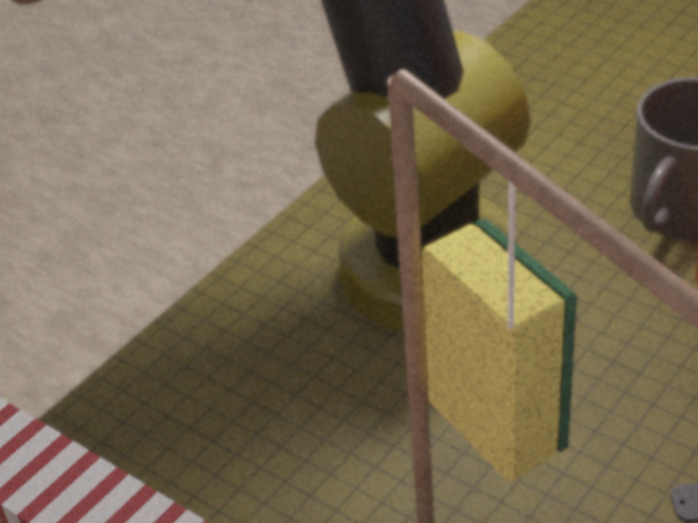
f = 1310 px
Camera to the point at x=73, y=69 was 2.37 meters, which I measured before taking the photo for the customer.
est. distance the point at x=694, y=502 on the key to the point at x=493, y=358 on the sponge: 0.32 meters.
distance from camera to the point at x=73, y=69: 2.37 meters.
